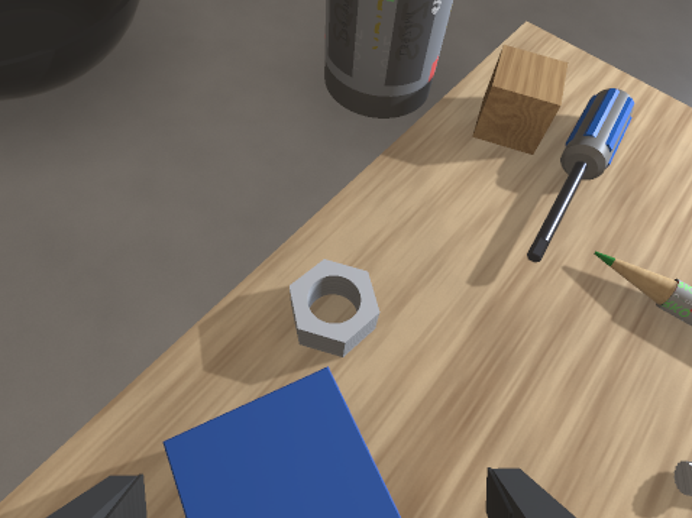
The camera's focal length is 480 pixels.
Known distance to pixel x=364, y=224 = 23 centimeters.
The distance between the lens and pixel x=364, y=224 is 23 centimeters.
